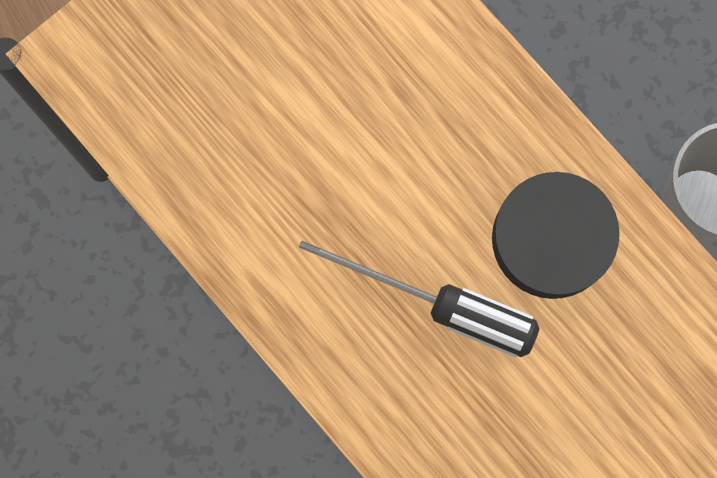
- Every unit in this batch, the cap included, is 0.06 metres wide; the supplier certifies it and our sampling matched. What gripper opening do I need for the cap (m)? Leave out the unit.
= 0.06
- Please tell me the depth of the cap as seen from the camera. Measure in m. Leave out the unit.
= 0.75
